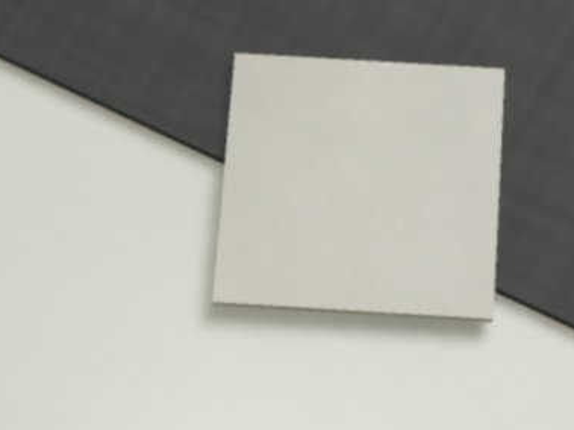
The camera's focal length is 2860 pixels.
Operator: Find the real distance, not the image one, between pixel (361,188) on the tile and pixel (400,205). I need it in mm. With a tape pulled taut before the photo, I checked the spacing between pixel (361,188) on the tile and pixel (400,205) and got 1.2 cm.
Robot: 12
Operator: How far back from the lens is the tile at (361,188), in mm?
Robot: 794
